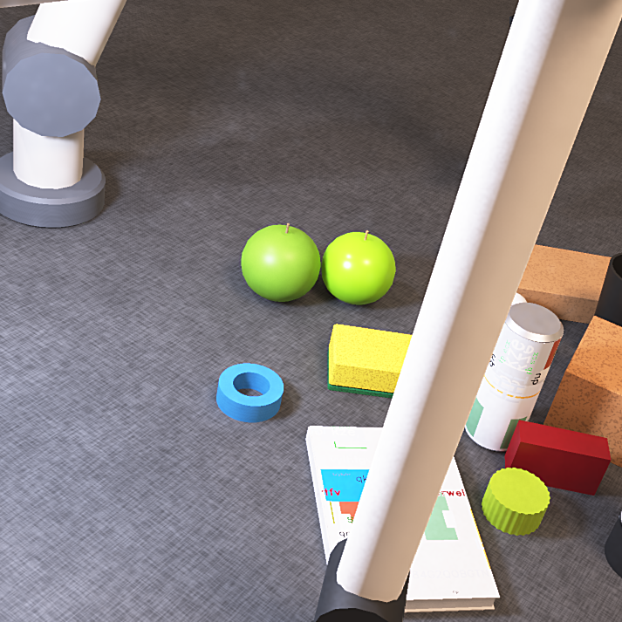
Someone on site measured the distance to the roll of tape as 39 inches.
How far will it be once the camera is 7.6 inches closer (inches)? 31.4
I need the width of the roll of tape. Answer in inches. 2.6
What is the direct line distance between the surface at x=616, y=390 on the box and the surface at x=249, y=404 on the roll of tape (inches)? 15.2
